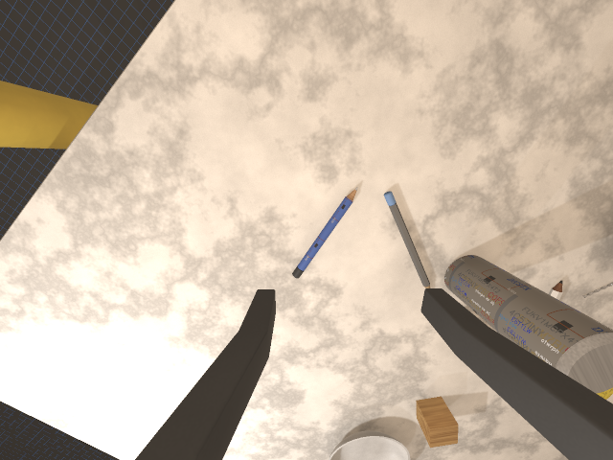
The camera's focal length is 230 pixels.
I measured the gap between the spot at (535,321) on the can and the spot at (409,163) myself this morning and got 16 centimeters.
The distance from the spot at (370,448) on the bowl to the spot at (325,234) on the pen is 35.8 centimeters.
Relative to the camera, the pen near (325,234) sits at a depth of 23.7 centimeters.
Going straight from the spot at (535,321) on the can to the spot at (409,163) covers 16 centimeters.
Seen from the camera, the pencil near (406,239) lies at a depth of 24.3 centimeters.
